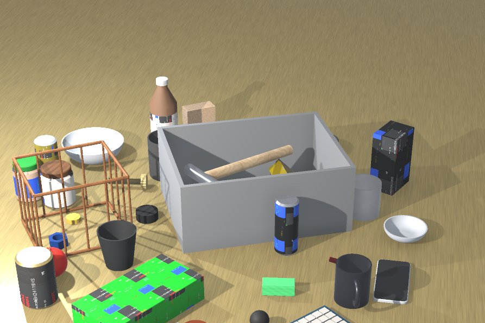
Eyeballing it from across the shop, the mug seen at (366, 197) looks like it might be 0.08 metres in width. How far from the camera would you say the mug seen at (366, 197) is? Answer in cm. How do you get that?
Real span: about 6.3 cm
Edges: (354, 196), (380, 198)
Span in pixels = sqrt((380 - 354)^2 + (198 - 196)^2) = 26 px
Focal length: about 970 px
Distance = focal length * real span / span in pixels = 970 * 6.3 / 26 = 235.0 cm
